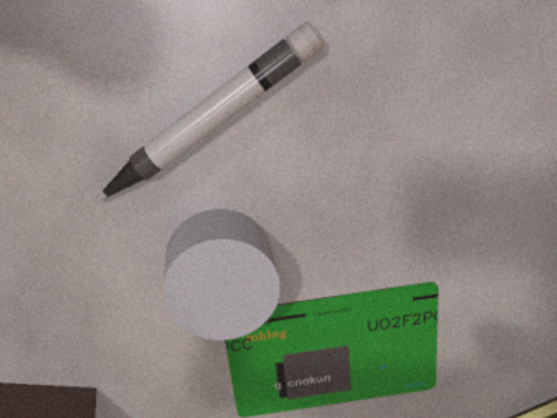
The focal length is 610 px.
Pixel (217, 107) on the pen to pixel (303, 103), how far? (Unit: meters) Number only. 0.03
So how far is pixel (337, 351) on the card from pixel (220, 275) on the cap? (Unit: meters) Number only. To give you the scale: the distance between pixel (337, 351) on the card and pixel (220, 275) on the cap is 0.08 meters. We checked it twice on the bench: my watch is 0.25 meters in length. 0.08
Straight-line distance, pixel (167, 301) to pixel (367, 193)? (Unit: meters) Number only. 0.09
